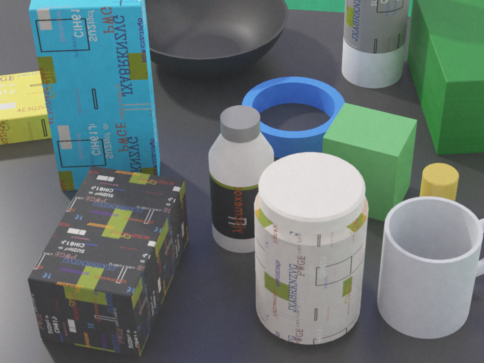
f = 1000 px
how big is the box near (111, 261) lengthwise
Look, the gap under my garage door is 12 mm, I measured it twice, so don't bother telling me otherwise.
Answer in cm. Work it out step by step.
Depth ≈ 75.3 cm
Edges: (72, 344), (143, 173)
Size in the image = √((143 − 72)² + (344 − 173)²) = 185 px
Real size = depth × size in the image / focal length = 75.3 × 185 / 1000 = 13.9 cm
